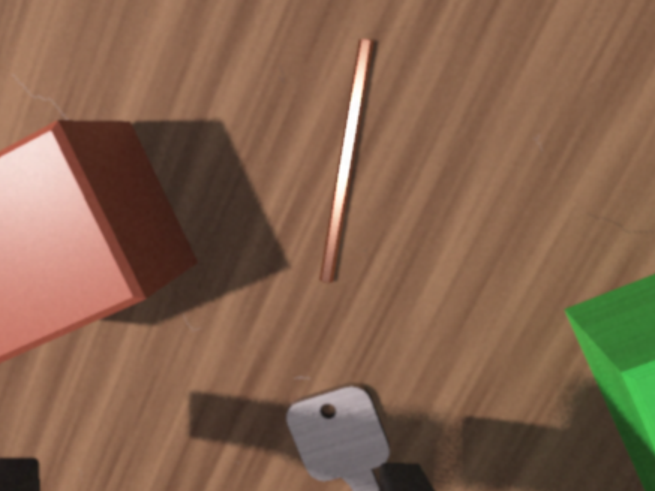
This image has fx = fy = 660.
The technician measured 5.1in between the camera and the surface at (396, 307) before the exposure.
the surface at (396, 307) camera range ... 5.1in.
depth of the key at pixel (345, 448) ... 5.2in.
